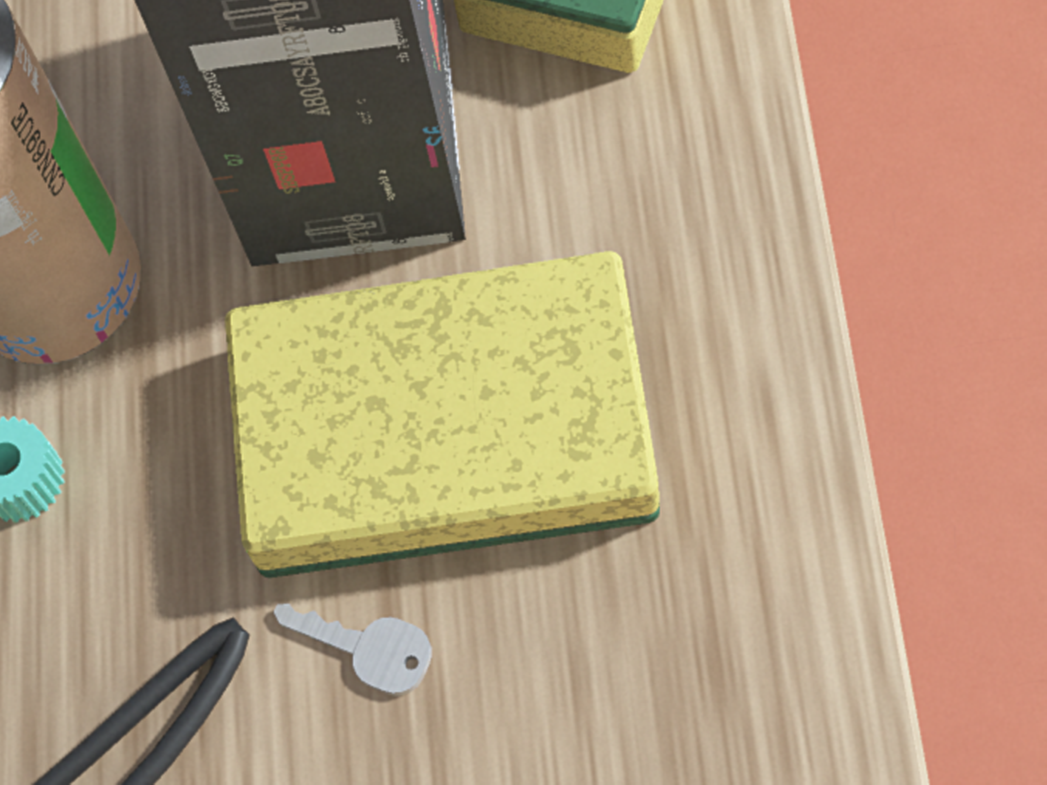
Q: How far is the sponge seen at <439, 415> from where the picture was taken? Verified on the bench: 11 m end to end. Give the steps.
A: 11 m can't be right, so I'll go by the picture.
Actual size ≈ 10.9 cm
Edges: (234, 444), (640, 385)
Size in the image = sqrt((640 - 234)^2 + (444 - 385)^2) = 410 px
Focal length ≈ 2200 px
Distance = focal length * actual size / size in the image = 2200 * 10.9 / 410 = 58.5 cm
